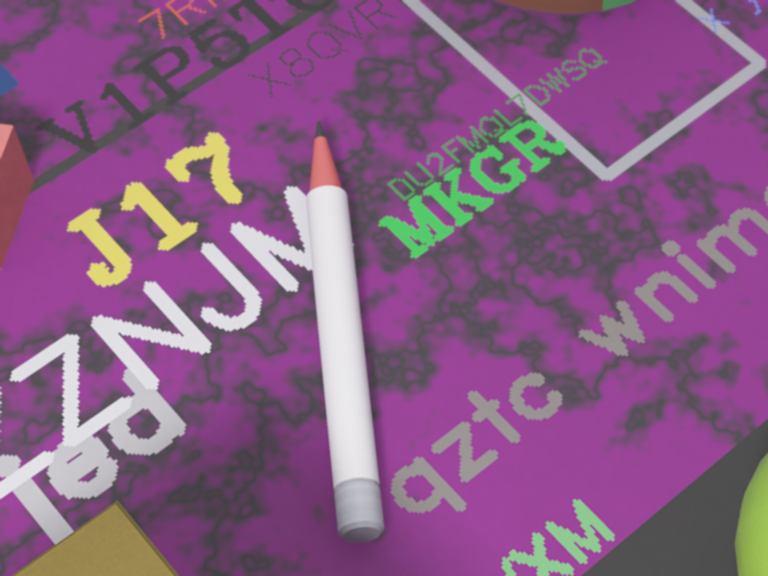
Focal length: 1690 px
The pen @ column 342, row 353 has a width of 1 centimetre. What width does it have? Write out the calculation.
True span = 1.0 cm (from the question)
Answer: 1.0 cm
